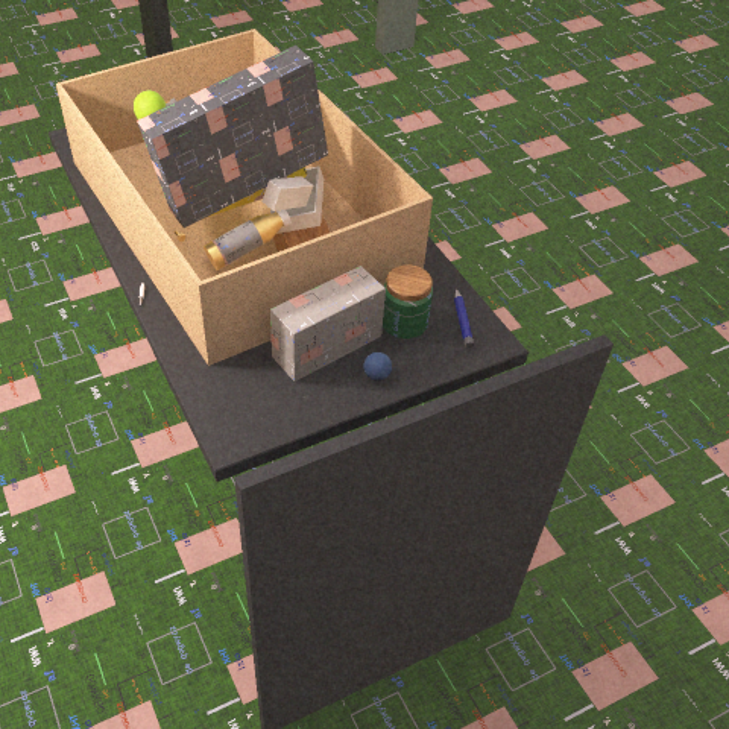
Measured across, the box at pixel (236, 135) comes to 19 centimeters.
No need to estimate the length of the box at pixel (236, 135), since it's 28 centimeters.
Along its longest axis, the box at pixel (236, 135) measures 28 centimeters.
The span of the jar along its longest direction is 11 centimeters.
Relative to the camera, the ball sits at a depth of 135 centimeters.
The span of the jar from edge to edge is 7 centimeters.
